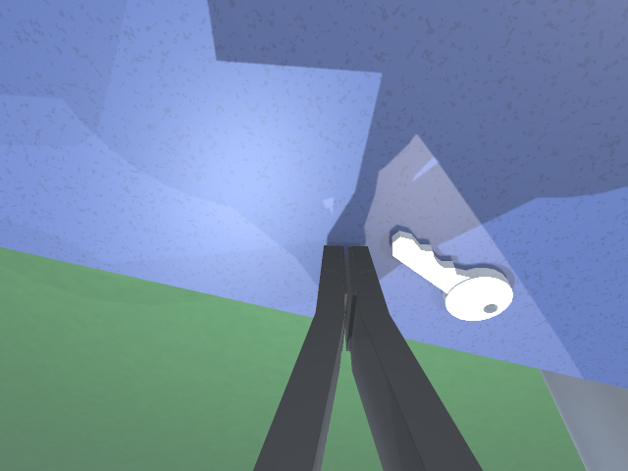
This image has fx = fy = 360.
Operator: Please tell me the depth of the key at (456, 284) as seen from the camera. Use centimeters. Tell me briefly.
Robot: Roughly 10.1 cm.
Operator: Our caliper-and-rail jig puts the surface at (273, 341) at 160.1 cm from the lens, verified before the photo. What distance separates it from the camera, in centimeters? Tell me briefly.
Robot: The depth is 160.1 cm.
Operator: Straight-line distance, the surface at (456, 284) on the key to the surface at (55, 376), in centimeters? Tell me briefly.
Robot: Straight line: 240.1 cm.
